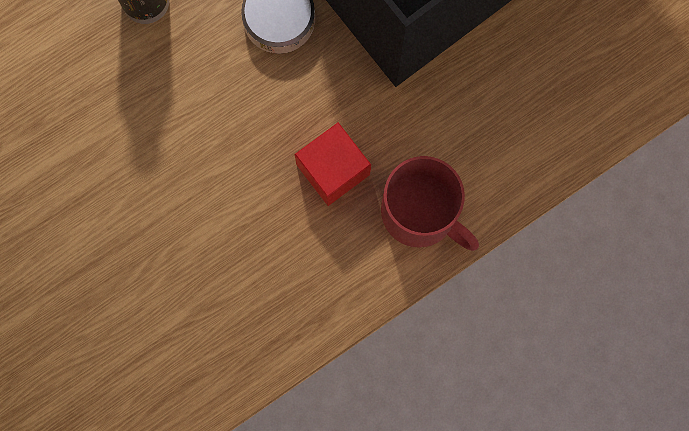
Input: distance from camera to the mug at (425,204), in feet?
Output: 4.5 feet
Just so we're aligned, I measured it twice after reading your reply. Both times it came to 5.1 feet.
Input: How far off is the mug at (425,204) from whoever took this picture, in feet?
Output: 5.1 feet
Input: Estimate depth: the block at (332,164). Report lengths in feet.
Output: 4.9 feet
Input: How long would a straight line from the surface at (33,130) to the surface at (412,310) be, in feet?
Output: 4 feet
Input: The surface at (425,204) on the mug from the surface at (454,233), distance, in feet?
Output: 0.2 feet
